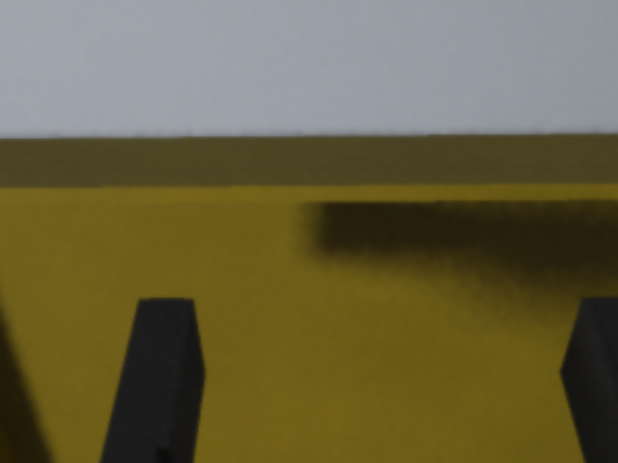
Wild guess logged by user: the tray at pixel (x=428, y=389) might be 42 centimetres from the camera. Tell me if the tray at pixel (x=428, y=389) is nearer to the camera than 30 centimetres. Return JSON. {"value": true}
